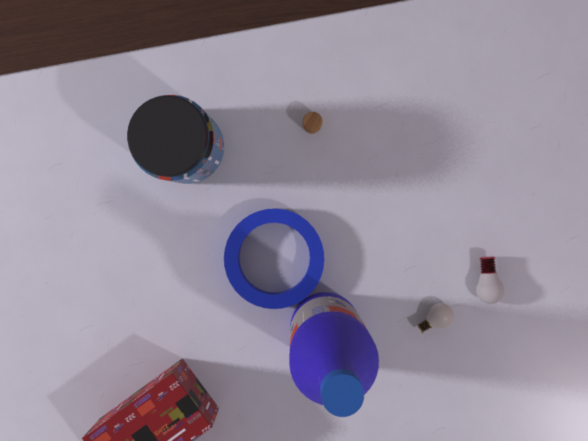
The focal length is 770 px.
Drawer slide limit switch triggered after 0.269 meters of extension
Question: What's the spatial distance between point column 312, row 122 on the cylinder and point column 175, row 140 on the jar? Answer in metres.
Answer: 0.167

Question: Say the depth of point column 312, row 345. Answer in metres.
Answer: 0.626

